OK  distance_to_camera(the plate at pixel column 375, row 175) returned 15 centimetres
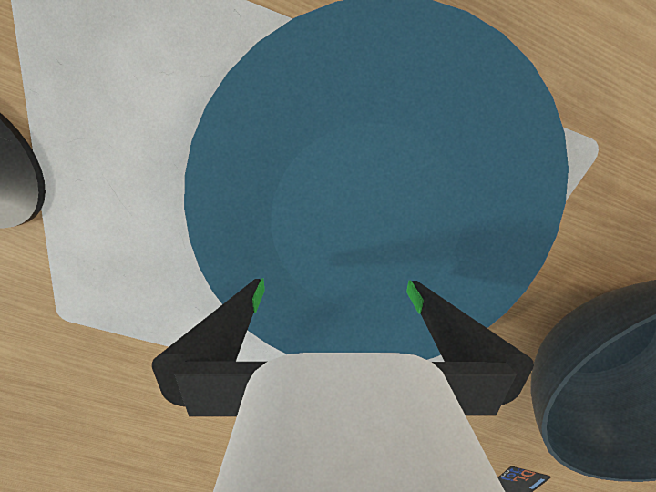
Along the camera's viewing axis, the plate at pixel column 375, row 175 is 15 centimetres out.
